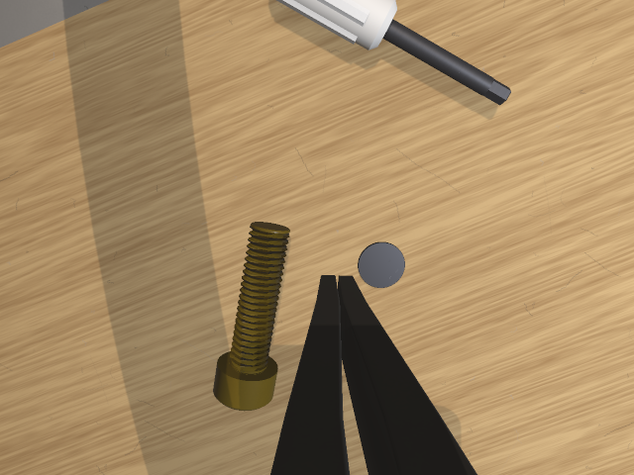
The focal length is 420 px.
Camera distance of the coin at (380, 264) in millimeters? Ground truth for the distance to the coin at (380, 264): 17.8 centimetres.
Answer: 178 mm
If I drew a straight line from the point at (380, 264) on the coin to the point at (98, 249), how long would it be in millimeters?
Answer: About 119 mm
